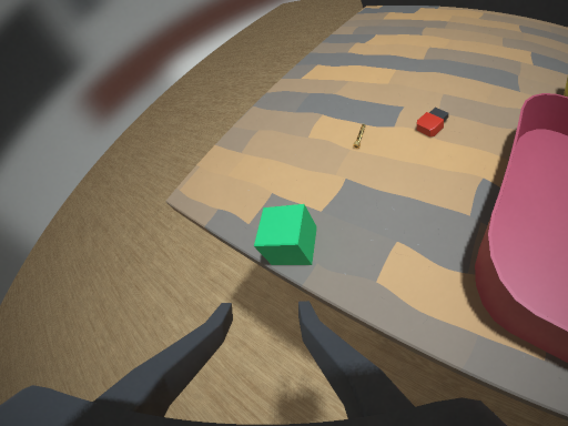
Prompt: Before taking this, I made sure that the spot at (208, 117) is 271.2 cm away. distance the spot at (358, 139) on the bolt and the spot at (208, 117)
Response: 264.1 cm

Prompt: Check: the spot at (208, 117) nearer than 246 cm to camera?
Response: nope

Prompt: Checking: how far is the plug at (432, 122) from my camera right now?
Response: 32.3 cm

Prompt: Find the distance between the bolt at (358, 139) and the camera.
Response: 36.5 cm

